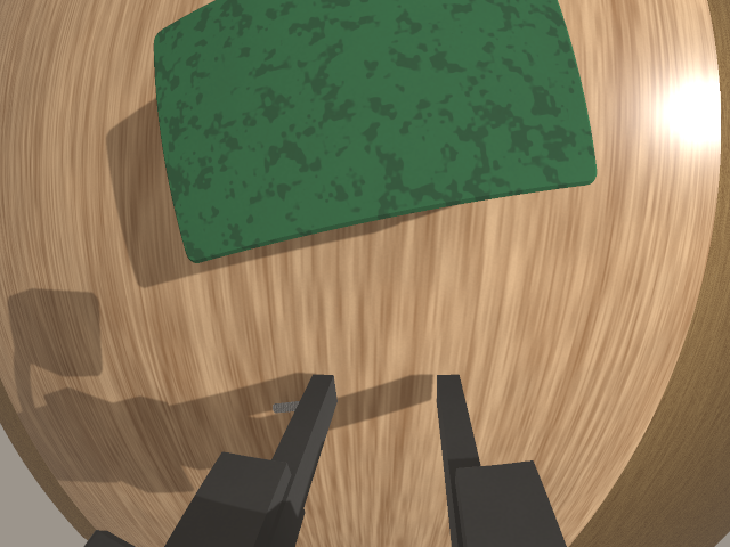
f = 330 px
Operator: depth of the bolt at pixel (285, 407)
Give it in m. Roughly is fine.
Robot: 0.12 metres
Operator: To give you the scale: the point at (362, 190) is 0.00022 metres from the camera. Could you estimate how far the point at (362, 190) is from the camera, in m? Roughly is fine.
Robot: About 0.06 metres, going by the photo. Is 0.00022 metres a typo?
